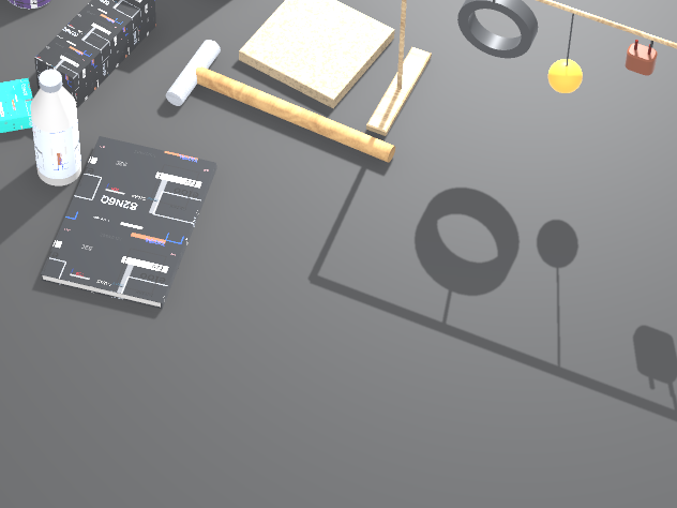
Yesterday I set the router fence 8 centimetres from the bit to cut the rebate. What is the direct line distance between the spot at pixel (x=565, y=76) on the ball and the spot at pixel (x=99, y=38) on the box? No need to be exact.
66 centimetres.
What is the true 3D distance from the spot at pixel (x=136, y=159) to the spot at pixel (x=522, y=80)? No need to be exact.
56 centimetres.
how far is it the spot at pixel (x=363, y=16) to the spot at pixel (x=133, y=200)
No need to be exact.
46 centimetres.
